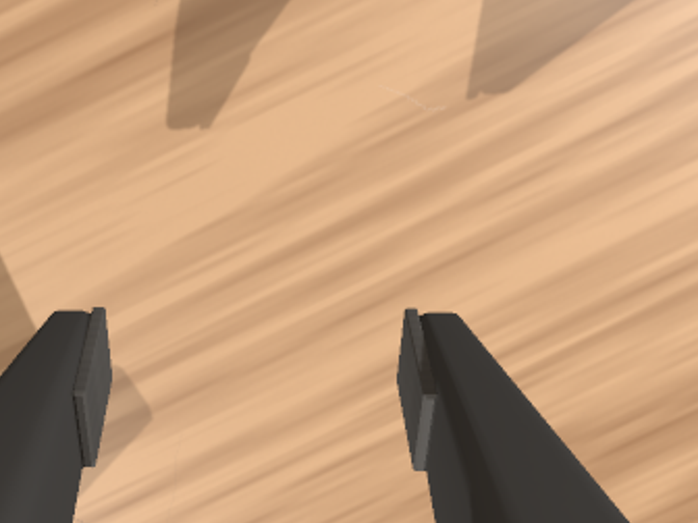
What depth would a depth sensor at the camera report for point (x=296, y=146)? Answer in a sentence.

The distance from the camera to point (x=296, y=146) is 153 mm.

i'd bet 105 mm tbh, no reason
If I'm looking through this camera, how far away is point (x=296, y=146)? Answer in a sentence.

Seen from the camera, point (x=296, y=146) lies at a depth of 153 mm.

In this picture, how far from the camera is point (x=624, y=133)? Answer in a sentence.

The range from the camera to point (x=624, y=133) is 164 mm.

